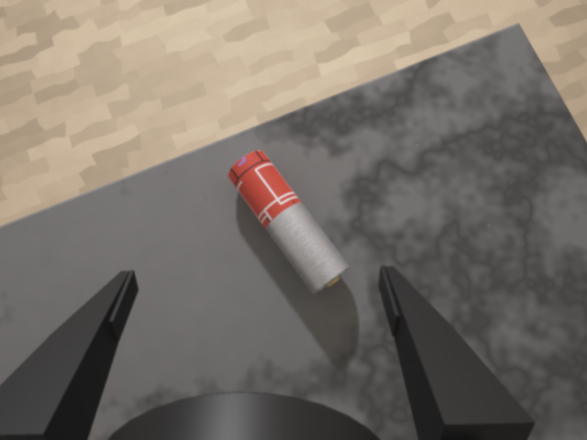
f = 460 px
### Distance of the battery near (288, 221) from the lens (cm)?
21

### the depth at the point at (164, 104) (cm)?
117

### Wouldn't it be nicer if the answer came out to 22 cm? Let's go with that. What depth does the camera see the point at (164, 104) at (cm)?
117

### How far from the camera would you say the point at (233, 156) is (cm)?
24

